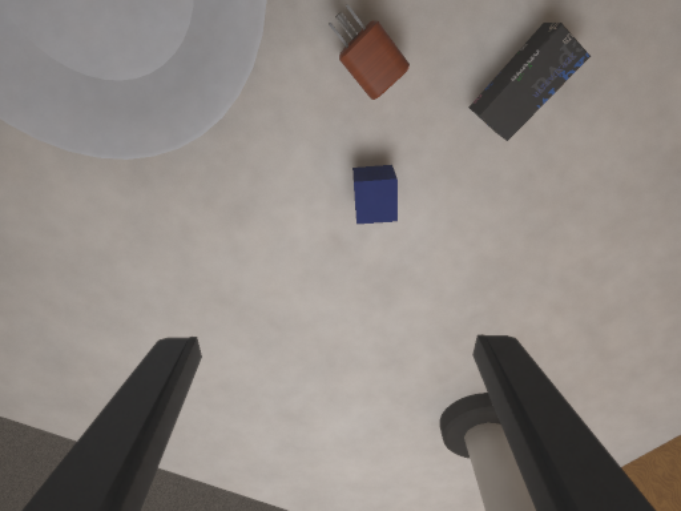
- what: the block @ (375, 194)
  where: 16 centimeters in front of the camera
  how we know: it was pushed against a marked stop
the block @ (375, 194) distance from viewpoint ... 16 centimeters.
